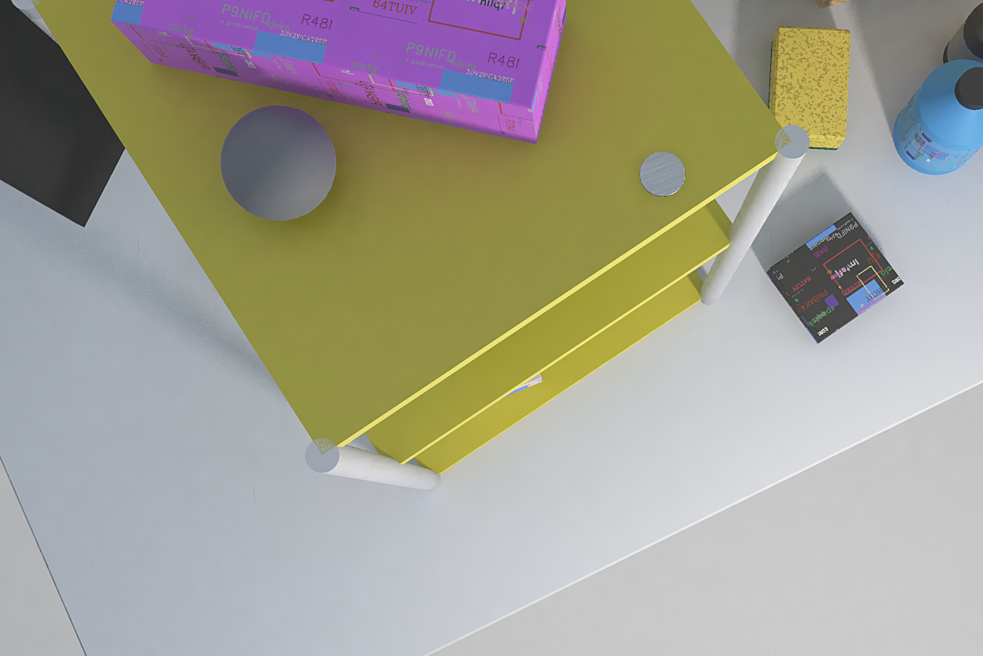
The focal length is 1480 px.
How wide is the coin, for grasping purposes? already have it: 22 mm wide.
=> 22 mm
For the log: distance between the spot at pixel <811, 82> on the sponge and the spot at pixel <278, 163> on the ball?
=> approximately 640 mm
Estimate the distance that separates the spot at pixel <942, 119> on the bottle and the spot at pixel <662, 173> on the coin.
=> approximately 477 mm
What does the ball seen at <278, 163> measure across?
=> approximately 54 mm
